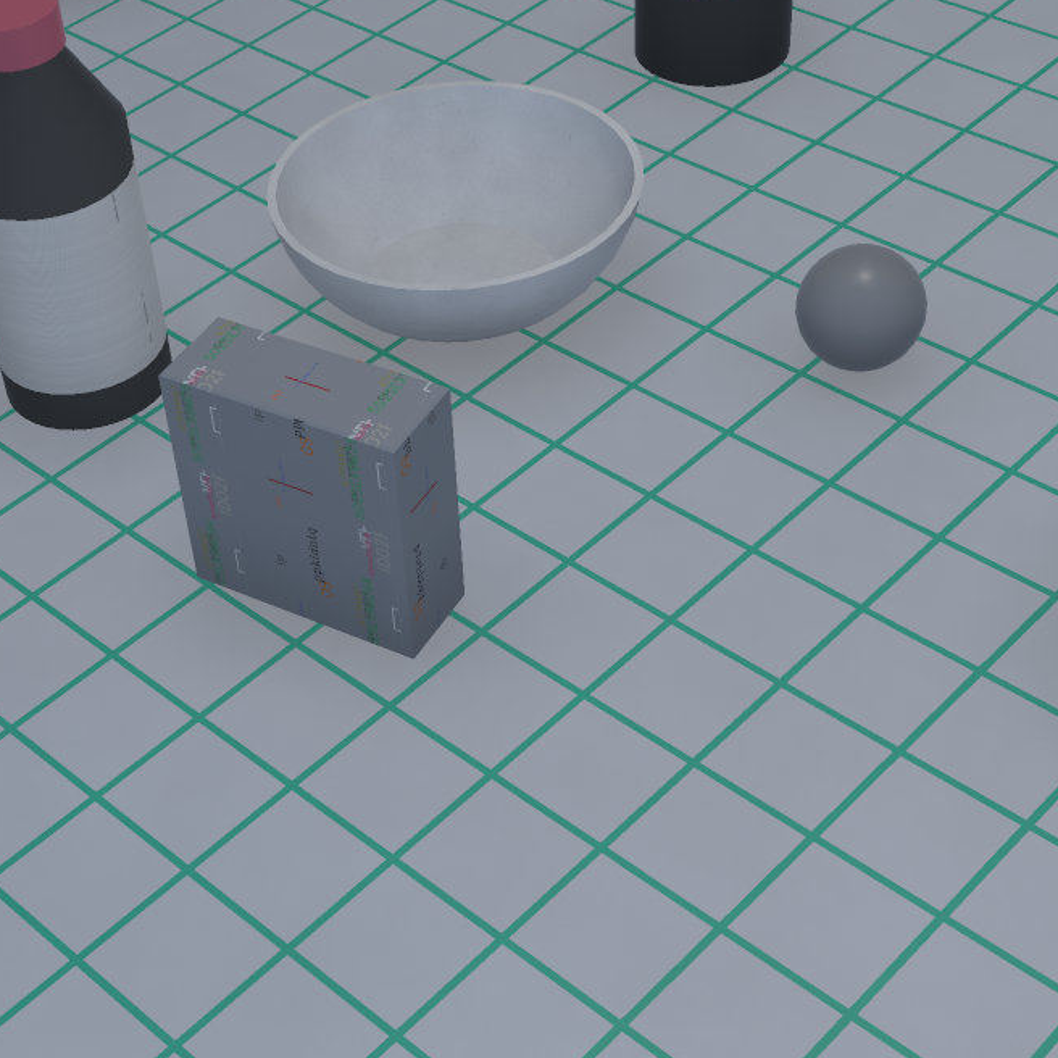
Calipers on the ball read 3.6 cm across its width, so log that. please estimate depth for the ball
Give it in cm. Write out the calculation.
Real size ≈ 3.6 cm (as stated)
Edge pixels: (795, 307), (926, 307)
Apparent size = 926 − 795 = 131 px
Focal length ≈ 2050 px
Depth = focal length × real size ÷ apparent size = 2050 × 3.6 ÷ 131 = 56.3 cm
